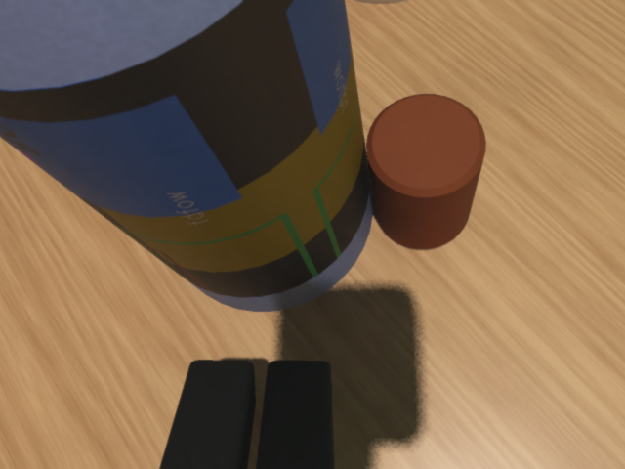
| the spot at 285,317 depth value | 14.5 centimetres. |
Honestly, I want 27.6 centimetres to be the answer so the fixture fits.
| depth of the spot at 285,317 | 14.5 centimetres. |
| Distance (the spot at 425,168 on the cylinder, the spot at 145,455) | 9.5 centimetres. |
